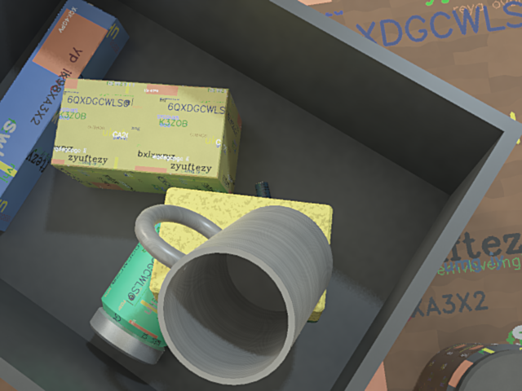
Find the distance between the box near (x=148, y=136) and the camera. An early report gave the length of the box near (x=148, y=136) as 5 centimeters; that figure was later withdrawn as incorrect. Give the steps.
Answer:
Actual span ≈ 13.4 cm
Opposite edges: (56, 131), (238, 144)
Span in the image = sqrt((238 - 56)^2 + (144 - 131)^2) = 182 px
Focal length ≈ 690 px
Depth = focal length * actual span / span in the image = 690 * 13.4 / 182 = 50.8 cm
